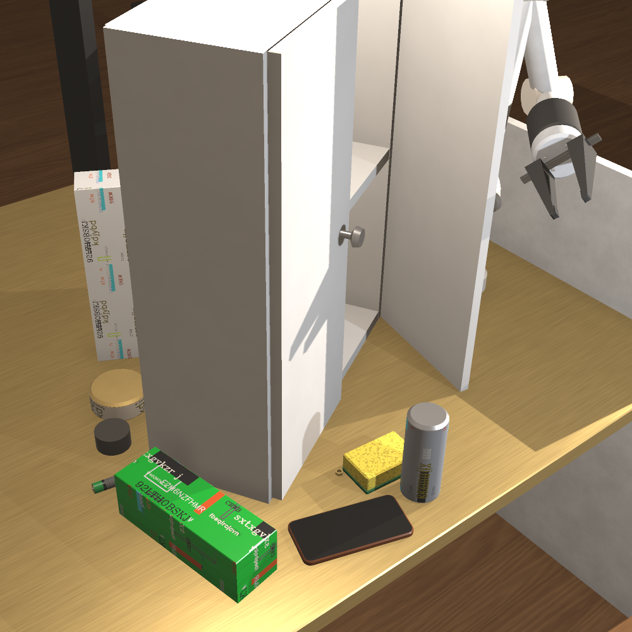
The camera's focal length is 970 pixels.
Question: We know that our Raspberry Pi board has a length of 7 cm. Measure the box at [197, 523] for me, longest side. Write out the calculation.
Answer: Depth ≈ 117.9 cm
Opposite edges: (125, 466), (269, 575)
Size in pixels = √((269 − 125)² + (575 − 466)²) = 181 px
Physical size = depth × size in pixels / focal length = 117.9 × 181 / 970 = 22.0 cm
